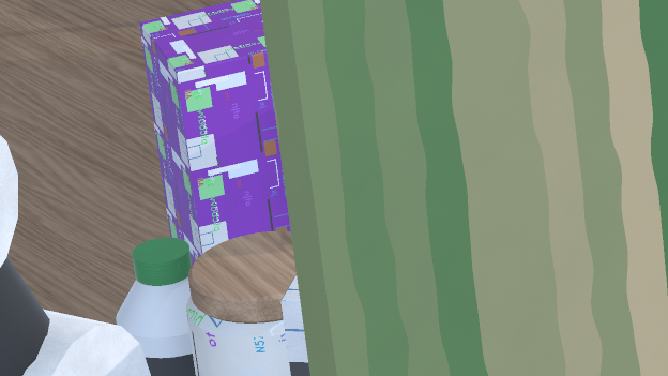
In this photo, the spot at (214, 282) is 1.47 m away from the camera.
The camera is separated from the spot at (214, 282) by 1.47 m.
